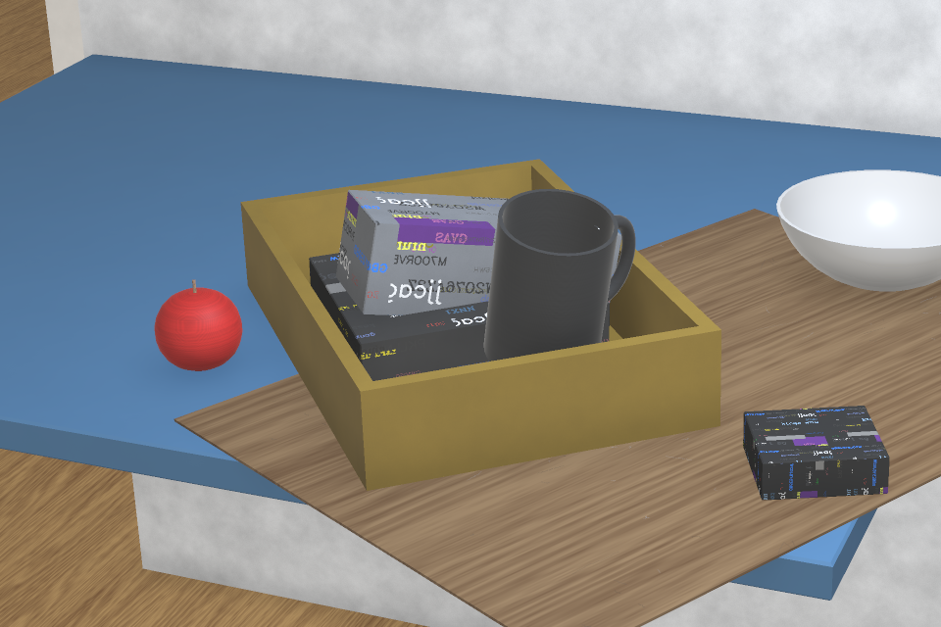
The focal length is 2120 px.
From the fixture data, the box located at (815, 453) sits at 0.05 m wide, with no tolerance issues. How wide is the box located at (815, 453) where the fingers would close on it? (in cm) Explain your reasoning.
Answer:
Physical size = 5.0 cm, as given
So the width is 5.0 cm.
